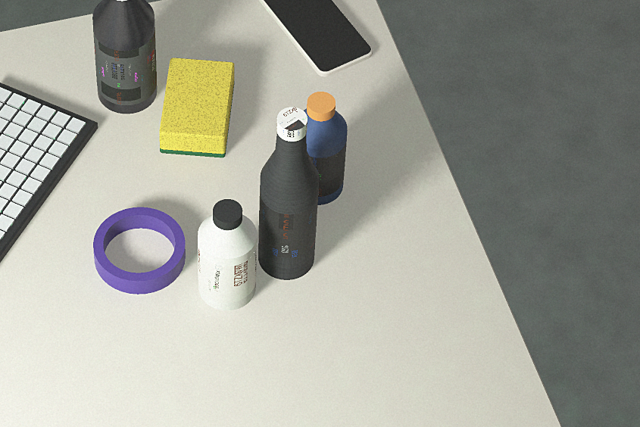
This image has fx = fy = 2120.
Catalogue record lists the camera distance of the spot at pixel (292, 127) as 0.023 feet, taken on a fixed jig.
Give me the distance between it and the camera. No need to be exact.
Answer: Roughly 7 feet. The 0.023 feet figure must have the wrong number or unit.
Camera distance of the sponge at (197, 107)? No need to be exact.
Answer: 8 feet
